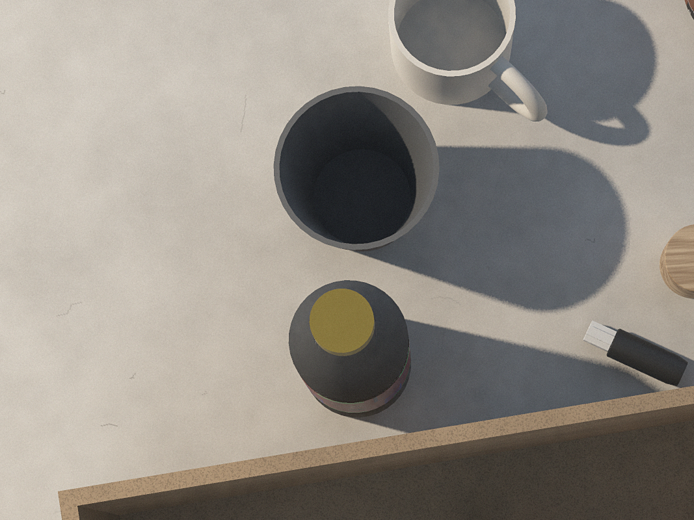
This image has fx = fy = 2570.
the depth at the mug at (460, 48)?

About 144 cm

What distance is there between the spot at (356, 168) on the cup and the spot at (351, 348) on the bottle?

About 26 cm

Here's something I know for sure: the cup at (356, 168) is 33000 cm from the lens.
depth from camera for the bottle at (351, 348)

About 119 cm

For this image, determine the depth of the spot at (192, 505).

About 141 cm

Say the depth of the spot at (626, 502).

About 140 cm

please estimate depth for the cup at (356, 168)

33000 cm can't be right. It looks like about 143 cm.

